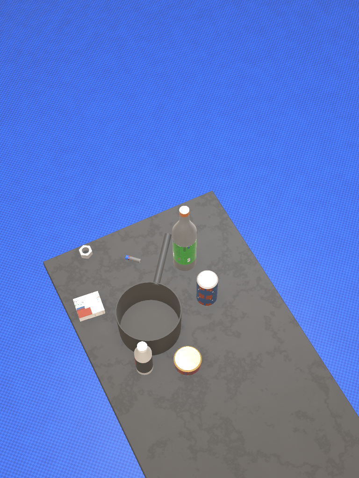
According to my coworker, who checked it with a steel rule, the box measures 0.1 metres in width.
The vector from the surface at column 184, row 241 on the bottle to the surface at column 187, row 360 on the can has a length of 0.45 metres.
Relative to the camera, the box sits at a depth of 3.08 metres.
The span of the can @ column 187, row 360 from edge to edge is 0.1 metres.
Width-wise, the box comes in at 0.1 metres.
